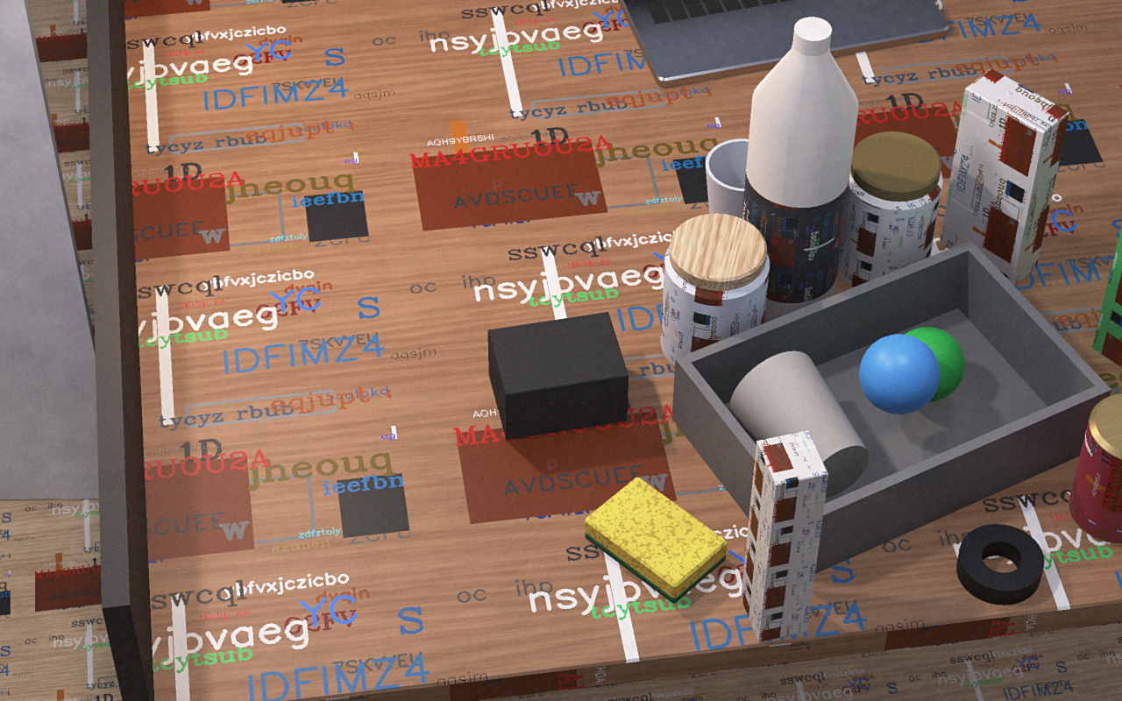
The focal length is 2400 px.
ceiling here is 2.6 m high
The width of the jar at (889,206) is 0.08 m.
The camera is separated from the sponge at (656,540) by 1.93 m.
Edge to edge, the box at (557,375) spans 0.11 m.
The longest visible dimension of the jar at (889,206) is 0.13 m.
